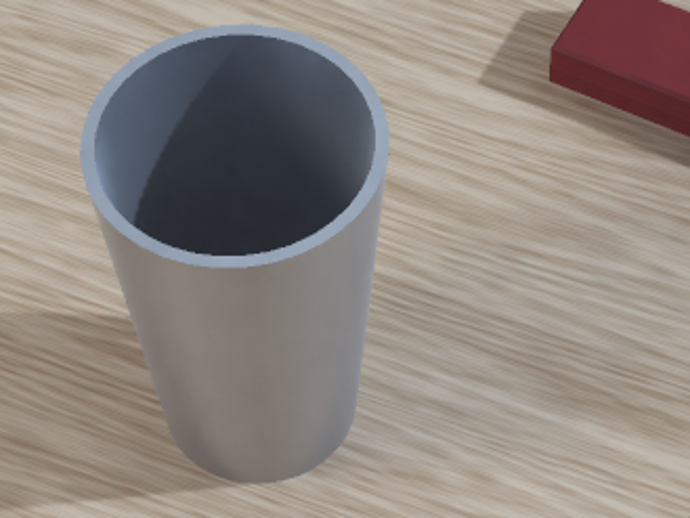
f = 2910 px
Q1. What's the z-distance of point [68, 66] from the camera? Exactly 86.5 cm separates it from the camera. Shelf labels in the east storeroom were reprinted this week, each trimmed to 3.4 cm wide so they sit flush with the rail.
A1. 86.5 cm

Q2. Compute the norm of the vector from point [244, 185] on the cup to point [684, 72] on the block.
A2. 14.7 cm

